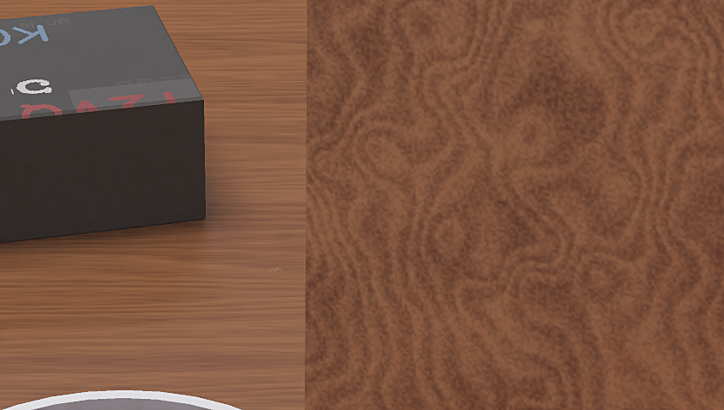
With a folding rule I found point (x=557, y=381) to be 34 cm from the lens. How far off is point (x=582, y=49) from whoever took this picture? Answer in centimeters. 31.7 cm
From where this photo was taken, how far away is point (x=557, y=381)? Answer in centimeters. 34 cm
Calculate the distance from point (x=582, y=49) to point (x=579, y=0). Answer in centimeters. 0.7 cm
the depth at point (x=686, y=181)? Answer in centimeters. 31.7 cm
